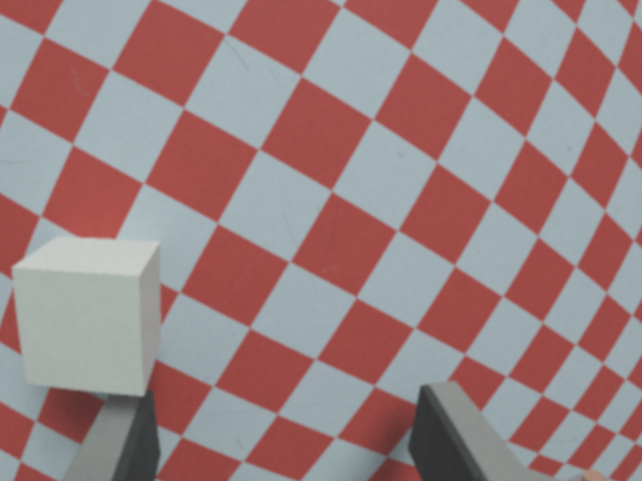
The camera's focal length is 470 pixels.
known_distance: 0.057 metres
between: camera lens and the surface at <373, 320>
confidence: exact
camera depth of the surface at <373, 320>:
0.057 metres
